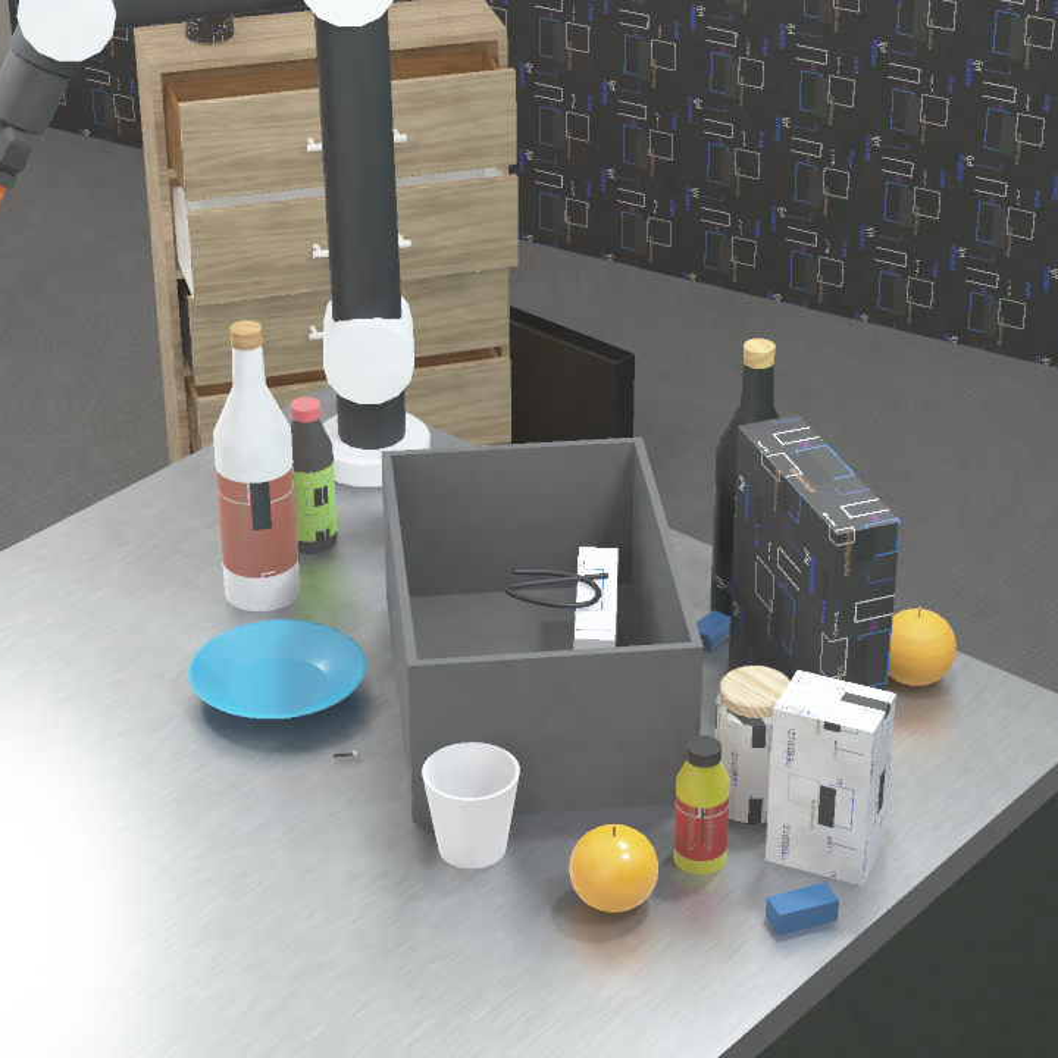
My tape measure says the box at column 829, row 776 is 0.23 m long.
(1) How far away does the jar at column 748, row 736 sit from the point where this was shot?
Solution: Approx. 3.11 m.
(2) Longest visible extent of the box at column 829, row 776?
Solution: 0.23 m.
